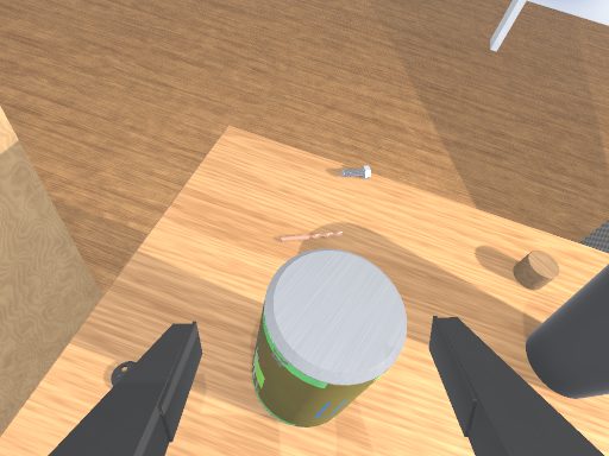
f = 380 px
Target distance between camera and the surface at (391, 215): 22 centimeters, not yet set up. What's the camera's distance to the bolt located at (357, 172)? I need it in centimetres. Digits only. 40
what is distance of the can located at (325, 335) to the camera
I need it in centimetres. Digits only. 18
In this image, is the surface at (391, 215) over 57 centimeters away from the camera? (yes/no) No
